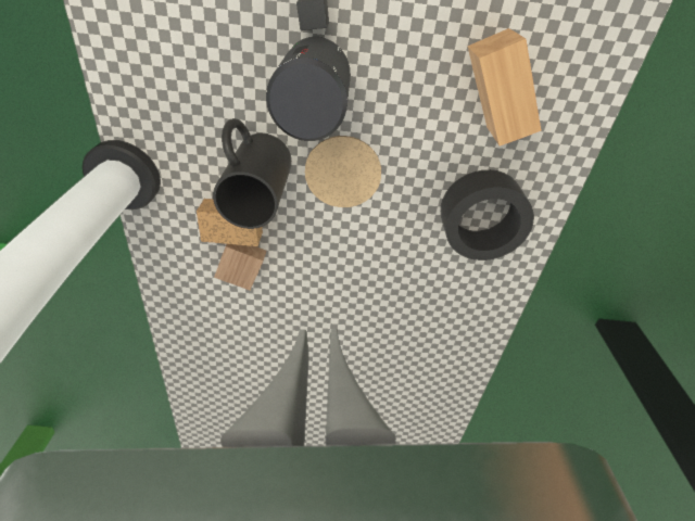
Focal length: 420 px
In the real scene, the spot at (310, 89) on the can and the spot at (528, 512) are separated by 36 cm, point to point.
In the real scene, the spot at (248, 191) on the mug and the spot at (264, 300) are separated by 21.7 cm, point to point.
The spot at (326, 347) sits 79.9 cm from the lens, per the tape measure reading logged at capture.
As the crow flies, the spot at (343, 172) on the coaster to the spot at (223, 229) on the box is 18.9 cm.
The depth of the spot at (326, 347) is 79.9 cm.
